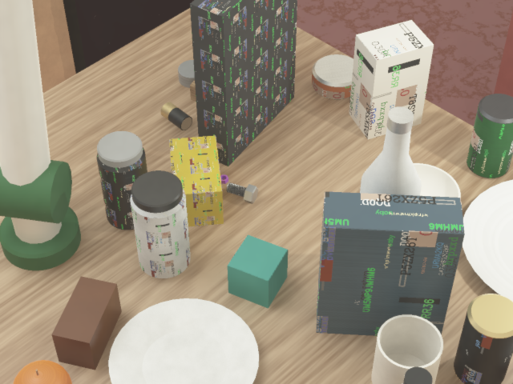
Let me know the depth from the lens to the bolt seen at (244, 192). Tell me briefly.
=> The bolt seen at (244, 192) sits about 1.44 meters away.
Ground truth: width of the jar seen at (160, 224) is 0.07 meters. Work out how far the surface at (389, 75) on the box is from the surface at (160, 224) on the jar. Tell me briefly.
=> Straight line: 0.44 meters.
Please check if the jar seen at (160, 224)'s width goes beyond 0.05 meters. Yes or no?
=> Yes
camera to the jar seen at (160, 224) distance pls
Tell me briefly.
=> Depth: 1.25 meters.
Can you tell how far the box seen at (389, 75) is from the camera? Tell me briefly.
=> Depth: 1.45 meters.
